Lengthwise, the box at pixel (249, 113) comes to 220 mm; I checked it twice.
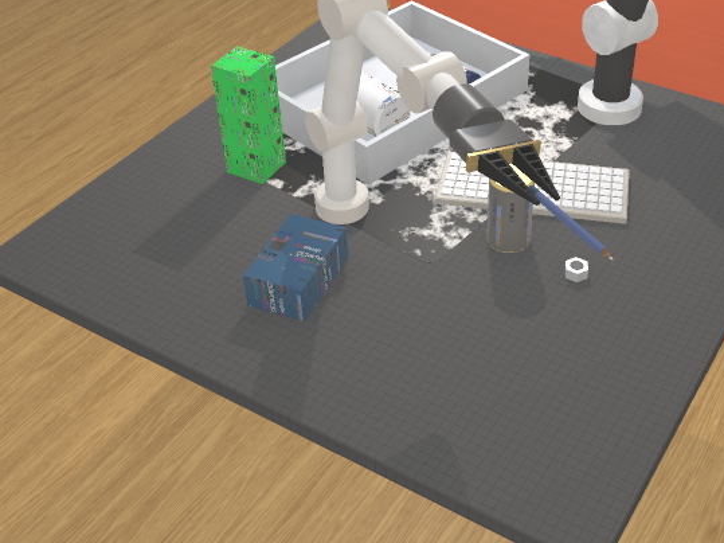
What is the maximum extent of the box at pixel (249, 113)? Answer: The longest visible dimension of the box at pixel (249, 113) is 220 mm.
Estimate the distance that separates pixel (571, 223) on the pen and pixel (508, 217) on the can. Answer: Straight-line distance, pixel (571, 223) on the pen to pixel (508, 217) on the can: 402 mm.
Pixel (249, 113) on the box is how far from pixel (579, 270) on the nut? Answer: The vector from pixel (579, 270) on the nut to pixel (249, 113) on the box has a length of 570 mm.
